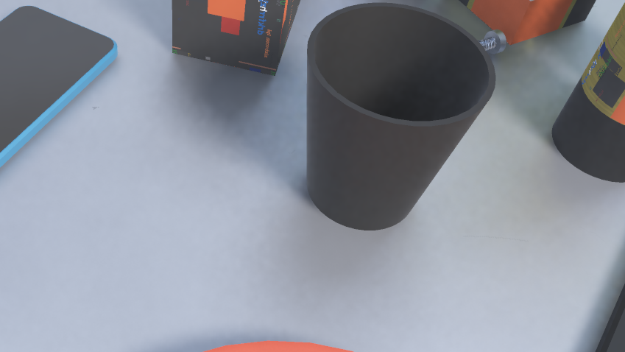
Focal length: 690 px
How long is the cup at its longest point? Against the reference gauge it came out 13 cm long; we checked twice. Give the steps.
Actual size ≈ 13.0 cm (your figure)
Answer: 13.0 cm
